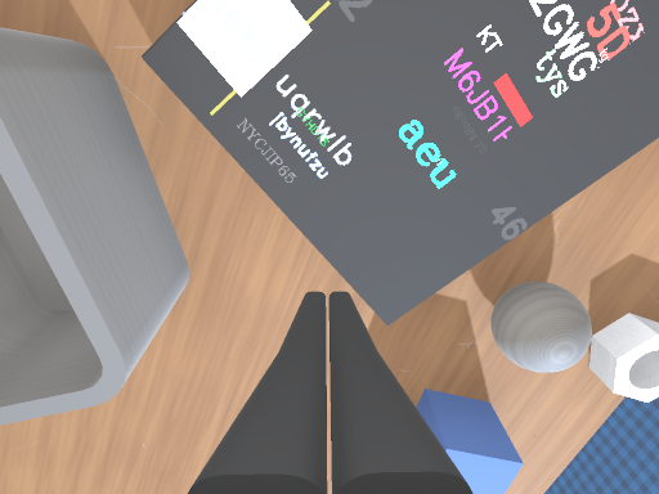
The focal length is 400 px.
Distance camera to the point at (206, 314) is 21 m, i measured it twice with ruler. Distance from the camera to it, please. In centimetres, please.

21 m can't be right. It looks like about 21 centimetres.

